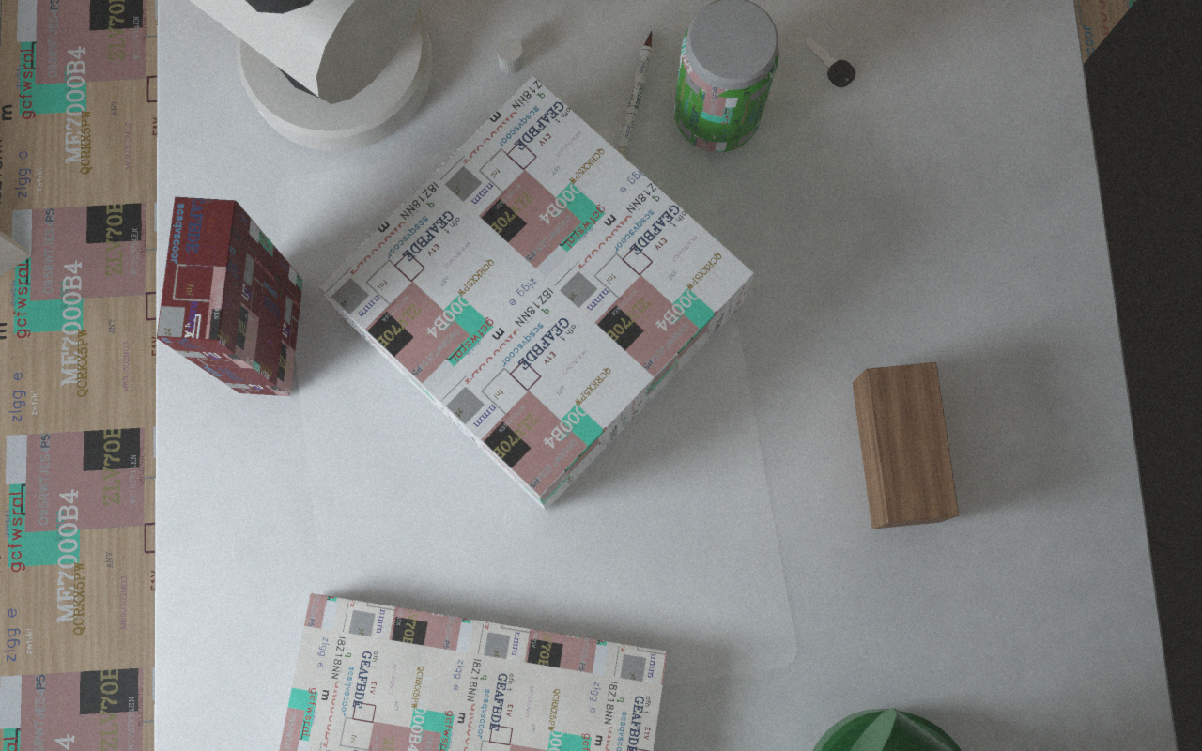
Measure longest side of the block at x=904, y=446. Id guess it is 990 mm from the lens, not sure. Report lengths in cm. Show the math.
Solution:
Depth ≈ 89.6 cm
Edge pixels: (894, 366), (915, 524)
Size in pixels = √((915 - 894)² + (524 - 366)²) = 159 px
Focal length ≈ 1340 px
Real size = depth × size in pixels / focal length = 89.6 × 159 / 1340 = 10.6 cm
